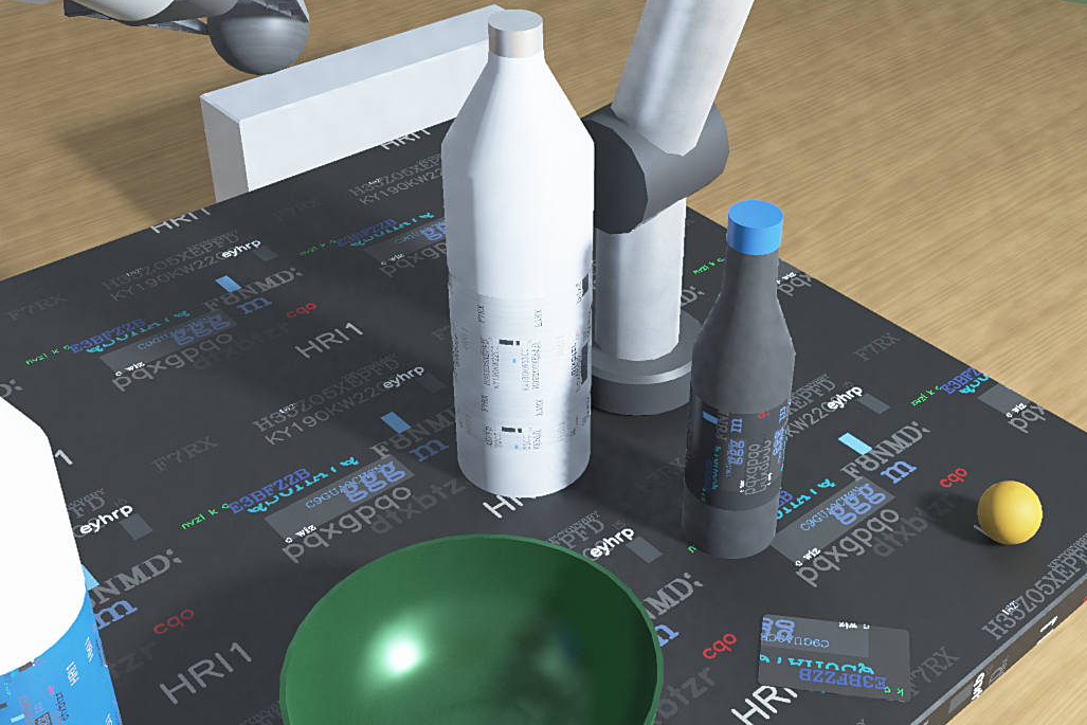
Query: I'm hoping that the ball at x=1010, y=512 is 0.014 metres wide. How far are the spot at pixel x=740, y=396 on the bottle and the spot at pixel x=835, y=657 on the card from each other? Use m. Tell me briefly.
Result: 0.161 metres or so.
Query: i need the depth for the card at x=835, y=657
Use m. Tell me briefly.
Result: The camera is 0.836 metres from the card at x=835, y=657.
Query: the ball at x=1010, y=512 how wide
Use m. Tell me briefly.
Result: Just about 0.039 metres.
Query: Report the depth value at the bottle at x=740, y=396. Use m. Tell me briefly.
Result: Looks like 0.827 metres.
